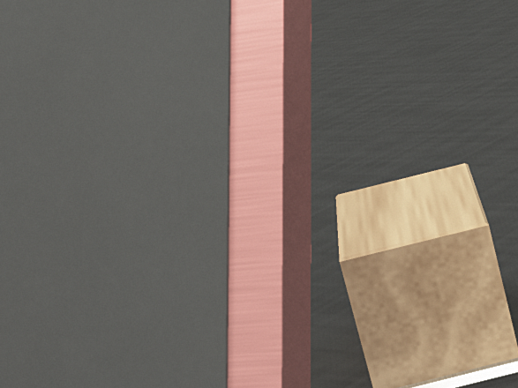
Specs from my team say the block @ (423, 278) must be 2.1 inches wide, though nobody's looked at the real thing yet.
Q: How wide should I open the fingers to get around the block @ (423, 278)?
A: roughly 1.5 inches
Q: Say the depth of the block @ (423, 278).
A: Maybe 18.4 inches.
